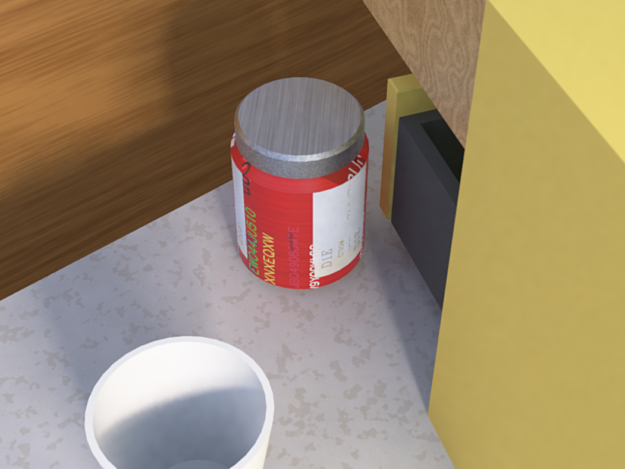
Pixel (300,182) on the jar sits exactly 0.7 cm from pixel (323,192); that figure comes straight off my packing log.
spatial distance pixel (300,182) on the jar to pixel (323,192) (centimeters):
0.7
